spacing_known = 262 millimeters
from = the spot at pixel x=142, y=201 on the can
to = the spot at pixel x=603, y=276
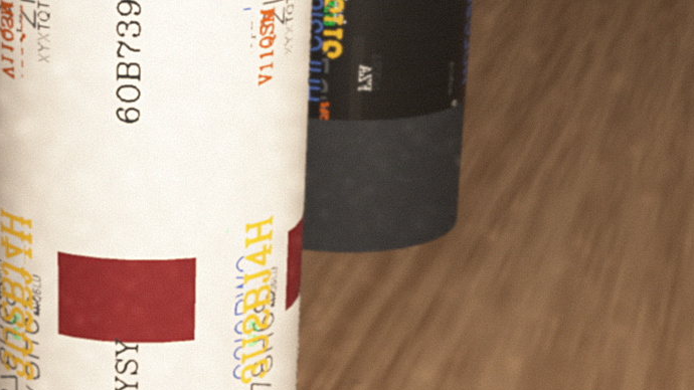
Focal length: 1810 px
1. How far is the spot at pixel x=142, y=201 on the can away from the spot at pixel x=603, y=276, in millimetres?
262
